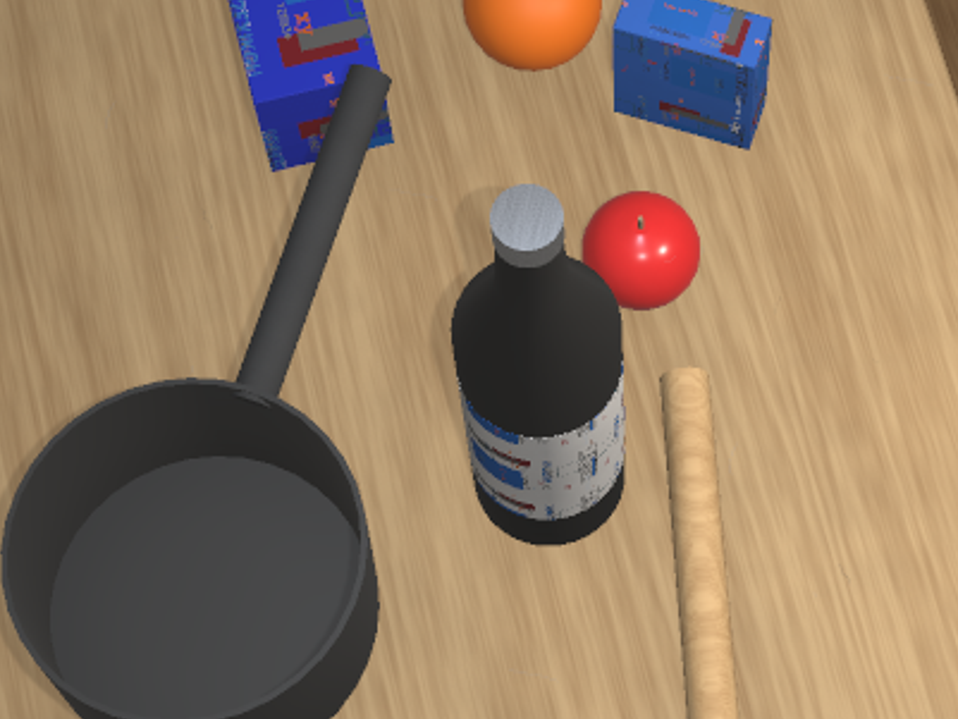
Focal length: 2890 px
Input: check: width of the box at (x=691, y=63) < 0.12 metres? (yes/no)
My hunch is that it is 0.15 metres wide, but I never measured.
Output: Yes
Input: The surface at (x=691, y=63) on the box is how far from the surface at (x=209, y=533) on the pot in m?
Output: ~0.34 metres
